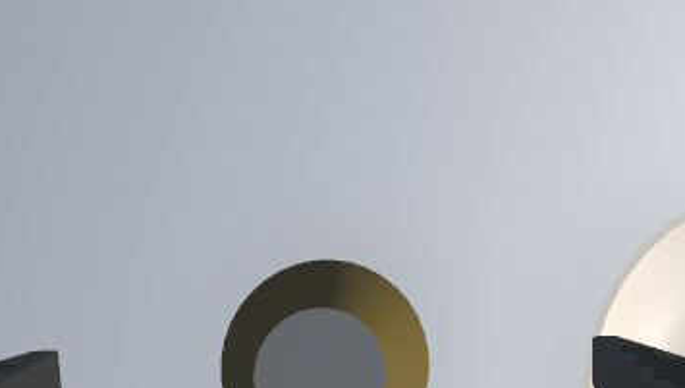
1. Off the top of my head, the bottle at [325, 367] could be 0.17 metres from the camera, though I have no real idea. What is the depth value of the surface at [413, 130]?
About 0.366 metres.
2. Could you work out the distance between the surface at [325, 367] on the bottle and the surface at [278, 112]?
About 0.161 metres.
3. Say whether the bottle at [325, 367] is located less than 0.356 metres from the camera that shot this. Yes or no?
Yes.
